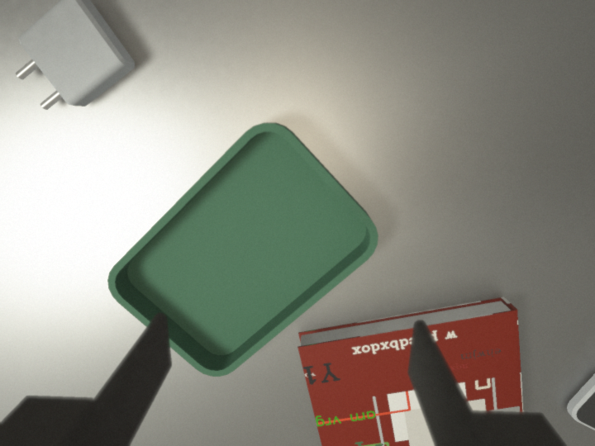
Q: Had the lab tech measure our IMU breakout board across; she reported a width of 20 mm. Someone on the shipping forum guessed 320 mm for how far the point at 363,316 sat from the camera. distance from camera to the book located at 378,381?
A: Around 238 mm.
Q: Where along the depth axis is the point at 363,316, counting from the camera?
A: Roughly 244 mm from the viewpoint.
